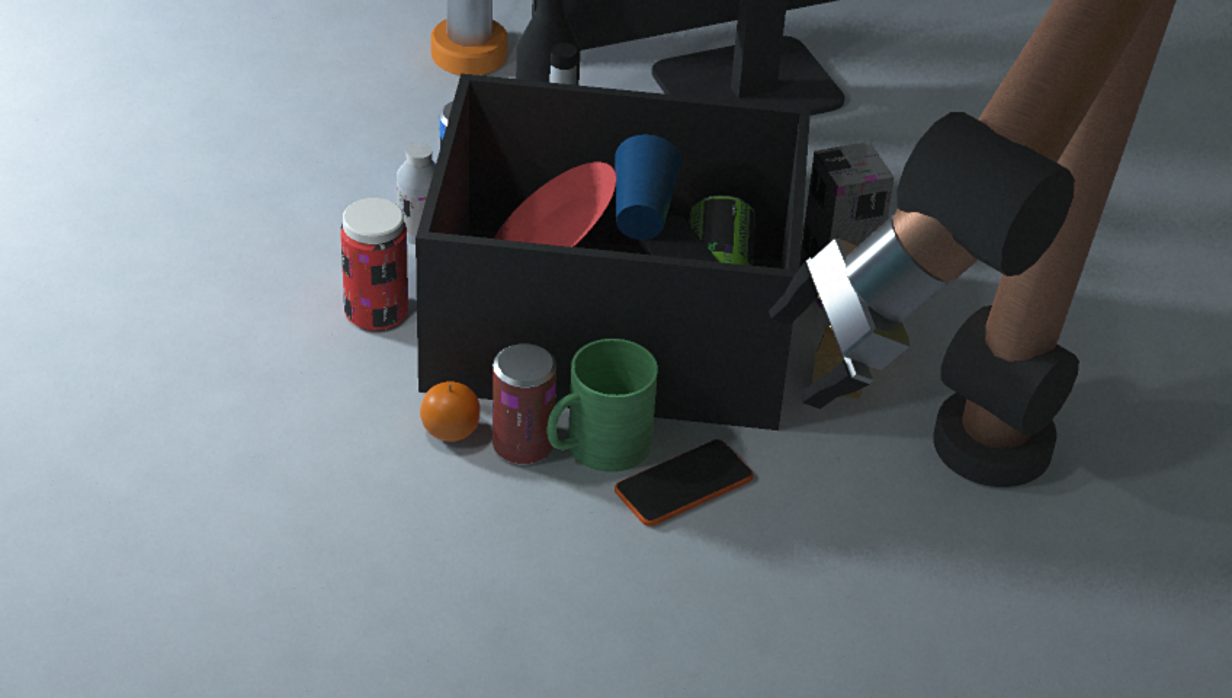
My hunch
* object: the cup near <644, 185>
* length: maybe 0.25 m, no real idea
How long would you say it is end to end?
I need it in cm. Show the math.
Depth ~ 241.4 cm
Opposite edges: (647, 135), (647, 237)
Apparent size = 237 - 135 = 102 px
Focal length ~ 2200 px
Actual size = depth * apparent size / focal length = 241.4 * 102 / 2200 = 11.2 cm
